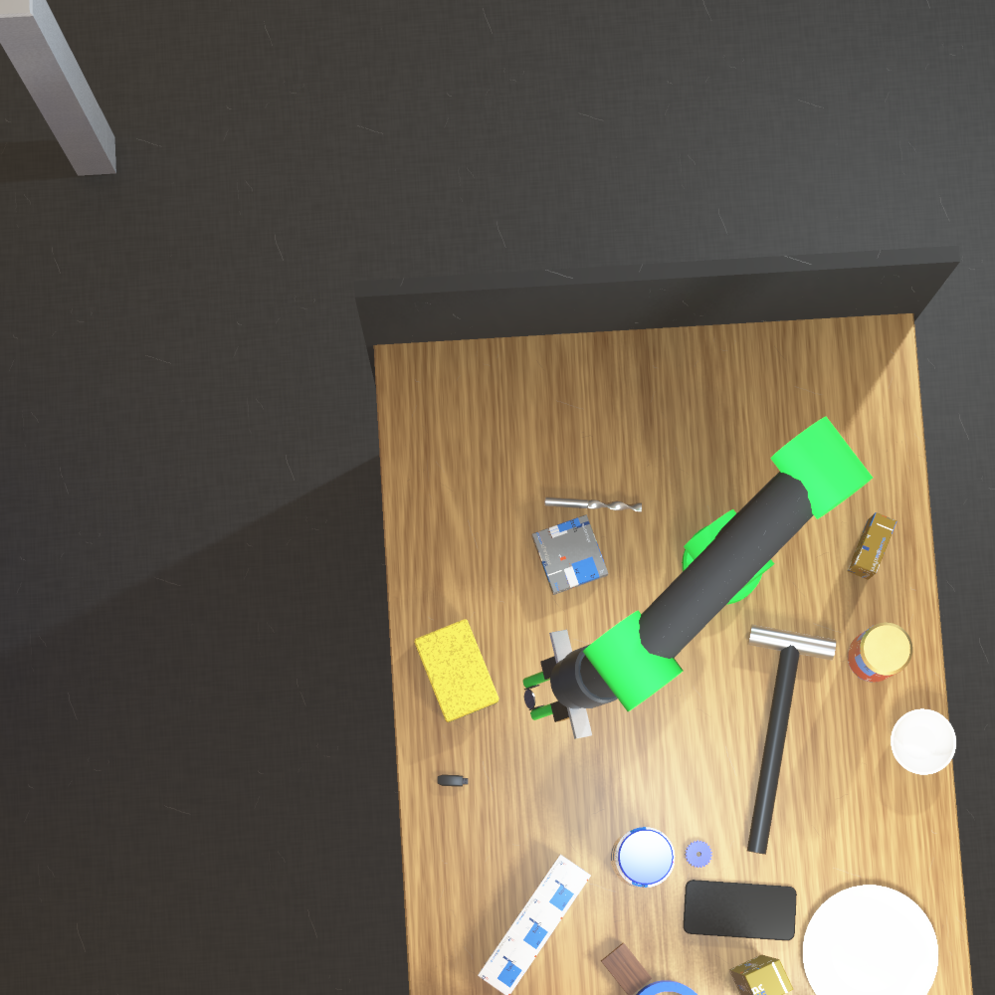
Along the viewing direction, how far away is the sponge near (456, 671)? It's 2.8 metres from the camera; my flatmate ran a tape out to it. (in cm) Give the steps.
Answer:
Distance from the camera ≈ 280.0 cm (as stated)
So the depth is 280.0 cm.
